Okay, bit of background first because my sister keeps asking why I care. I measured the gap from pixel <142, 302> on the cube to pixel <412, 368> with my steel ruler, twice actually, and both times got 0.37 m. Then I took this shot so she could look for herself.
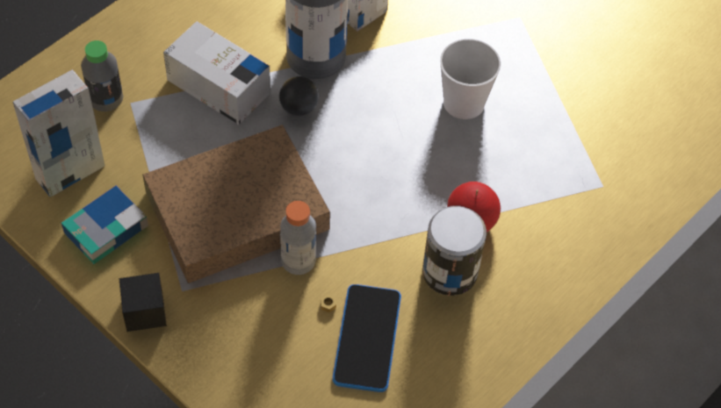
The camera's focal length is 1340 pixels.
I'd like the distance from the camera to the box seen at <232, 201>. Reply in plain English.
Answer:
The range from the camera to the box seen at <232, 201> is 1.87 m.
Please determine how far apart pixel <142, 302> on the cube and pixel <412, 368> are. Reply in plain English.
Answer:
The direct distance between pixel <142, 302> on the cube and pixel <412, 368> works out to 0.37 m.
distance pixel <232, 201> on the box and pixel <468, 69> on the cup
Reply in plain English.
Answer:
The segment joining pixel <232, 201> on the box and pixel <468, 69> on the cup has a length of 0.43 m.
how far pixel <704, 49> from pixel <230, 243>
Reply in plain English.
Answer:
Between pixel <704, 49> and pixel <230, 243>, the distance is 0.83 m.
